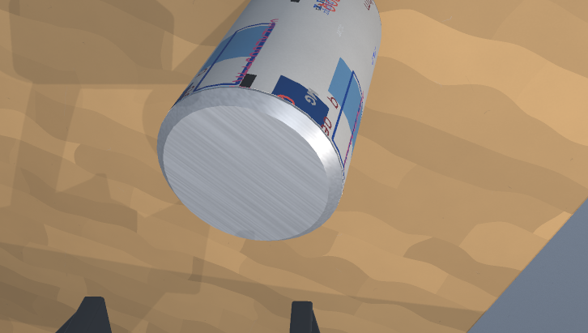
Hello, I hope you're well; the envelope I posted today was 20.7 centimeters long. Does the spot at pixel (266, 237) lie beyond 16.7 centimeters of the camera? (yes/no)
Yes.
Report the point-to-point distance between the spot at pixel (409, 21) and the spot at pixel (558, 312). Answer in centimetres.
133.5 centimeters.
